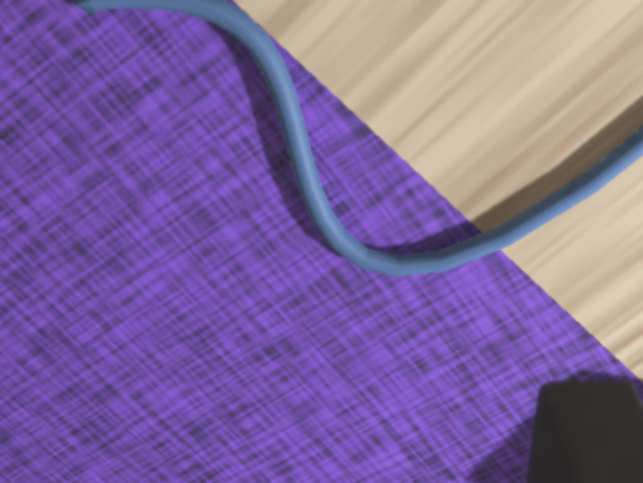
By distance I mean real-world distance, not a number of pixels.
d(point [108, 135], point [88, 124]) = 0.6 cm
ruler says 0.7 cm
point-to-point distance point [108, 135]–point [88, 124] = 0.7 cm
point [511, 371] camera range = 29.9 cm
